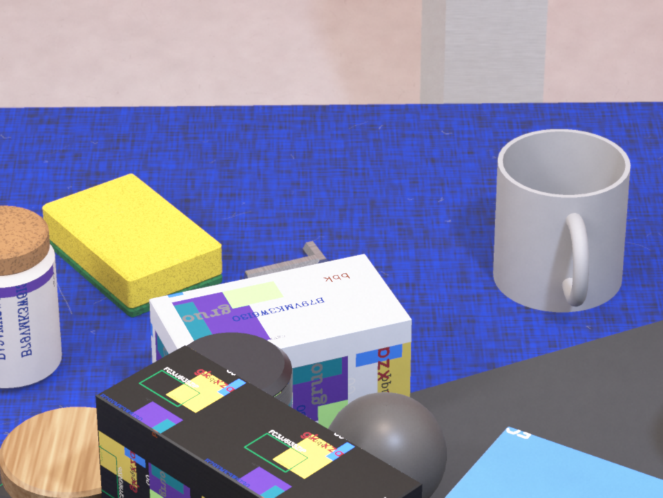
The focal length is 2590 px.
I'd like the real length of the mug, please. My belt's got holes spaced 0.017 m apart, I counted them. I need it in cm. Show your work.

Depth ≈ 163.6 cm
Edge pixels: (557, 311), (565, 129)
Size in pixels = √((565 - 557)² + (311 - 129)²) = 182 px
Actual size = depth · size in pixels / focal length = 163.6 · 182 / 2590 = 11.5 cm
